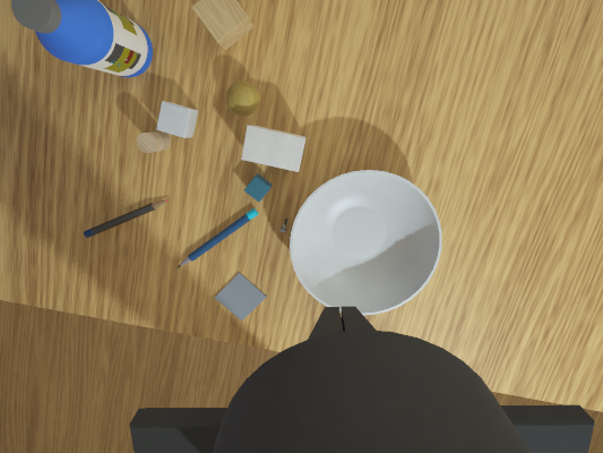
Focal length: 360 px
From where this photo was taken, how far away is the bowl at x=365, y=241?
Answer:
48.8 cm
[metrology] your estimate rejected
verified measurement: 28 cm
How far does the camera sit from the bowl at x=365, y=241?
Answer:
28 cm
